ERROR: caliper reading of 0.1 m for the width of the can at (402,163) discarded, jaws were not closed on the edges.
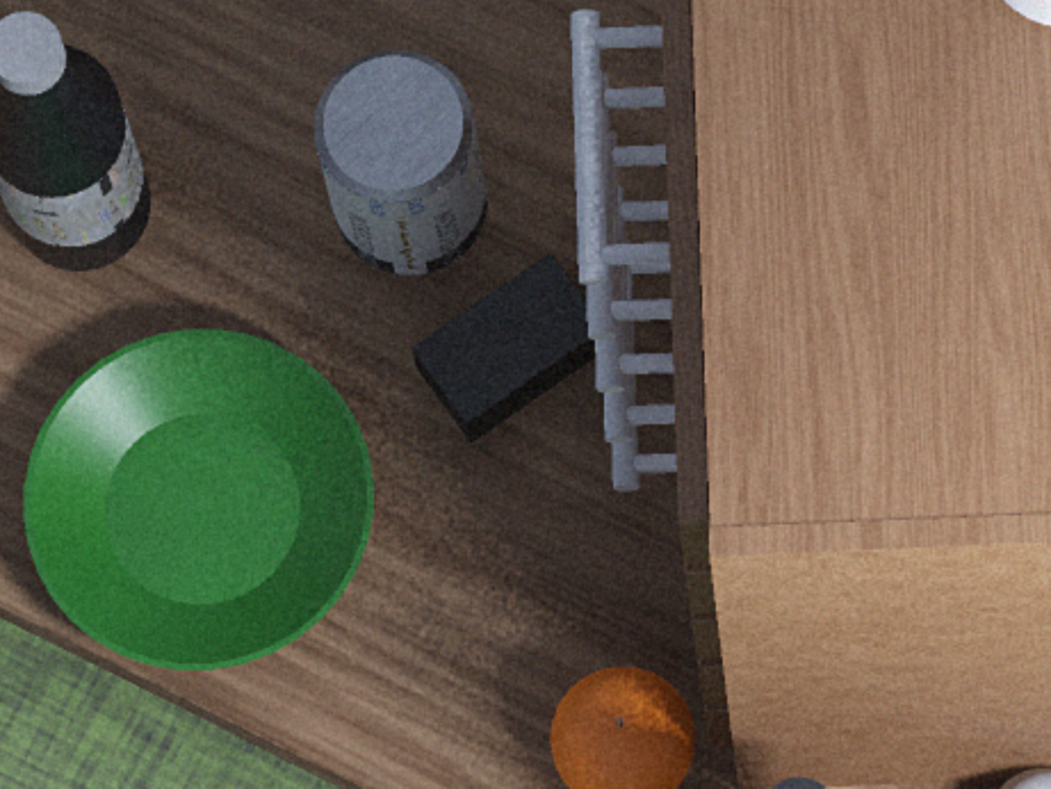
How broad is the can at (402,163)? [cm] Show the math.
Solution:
Distance from the camera ≈ 354.8 cm
Endpoints: (325, 177), (477, 147)
Span in pixels = √((477 − 325)² + (177 − 147)²) = 155 px
Focal length ≈ 8600 px
Physical span = distance from the camera × span in pixels / focal length = 354.8 × 155 / 8600 = 6.4 cm
